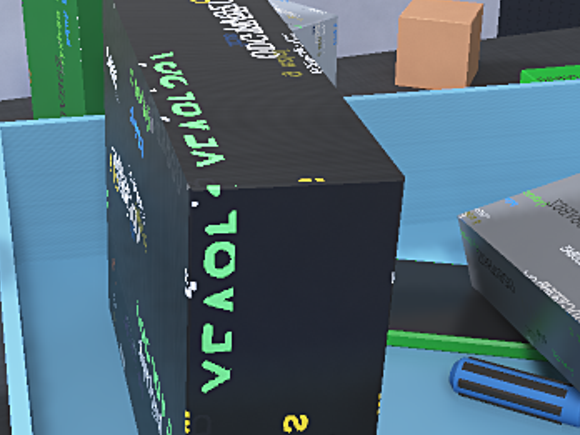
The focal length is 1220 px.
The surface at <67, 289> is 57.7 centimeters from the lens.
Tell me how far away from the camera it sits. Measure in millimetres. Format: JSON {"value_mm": 577}
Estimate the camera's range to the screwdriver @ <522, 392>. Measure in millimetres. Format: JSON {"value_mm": 481}
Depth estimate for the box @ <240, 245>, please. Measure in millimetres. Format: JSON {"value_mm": 322}
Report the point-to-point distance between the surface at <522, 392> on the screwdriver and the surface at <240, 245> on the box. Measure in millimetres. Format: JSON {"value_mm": 201}
